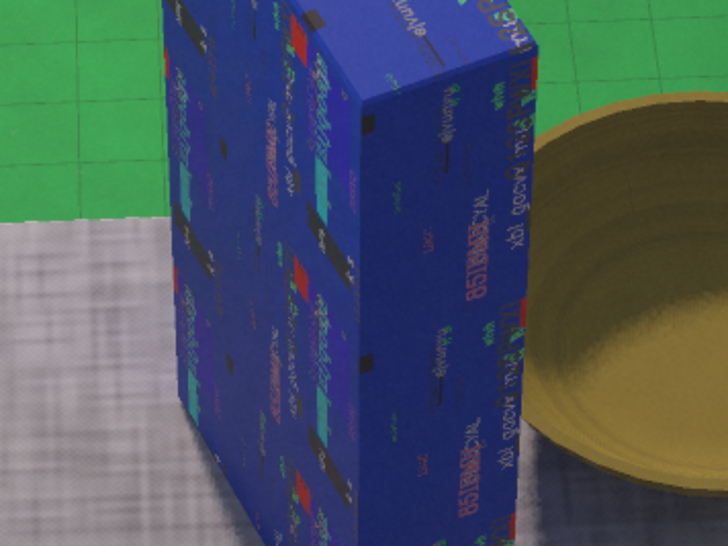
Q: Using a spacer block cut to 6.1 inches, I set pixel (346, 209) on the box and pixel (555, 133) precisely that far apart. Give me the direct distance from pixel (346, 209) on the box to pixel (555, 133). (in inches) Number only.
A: 6.1
